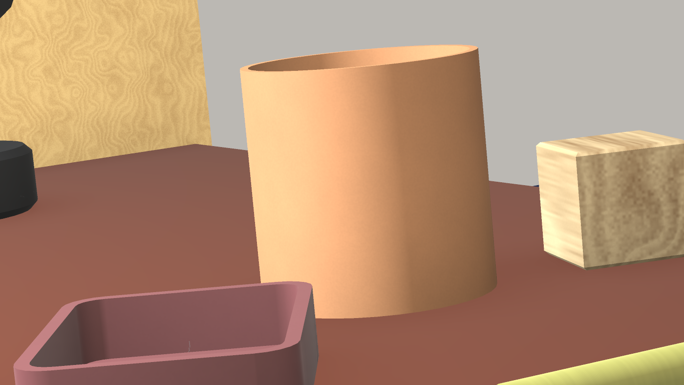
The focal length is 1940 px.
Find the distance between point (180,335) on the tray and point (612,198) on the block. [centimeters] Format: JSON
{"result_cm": 18.6}
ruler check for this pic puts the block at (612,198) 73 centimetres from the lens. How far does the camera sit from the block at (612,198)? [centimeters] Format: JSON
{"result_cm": 73}
